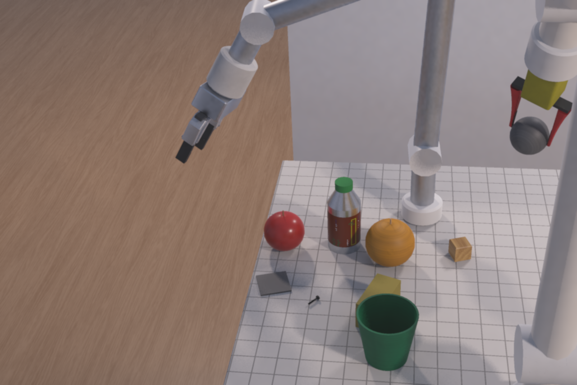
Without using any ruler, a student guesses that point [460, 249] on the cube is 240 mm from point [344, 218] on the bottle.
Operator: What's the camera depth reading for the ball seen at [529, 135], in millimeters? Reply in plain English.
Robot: 1238 mm.
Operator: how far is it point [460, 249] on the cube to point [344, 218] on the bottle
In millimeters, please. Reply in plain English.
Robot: It's about 199 mm.
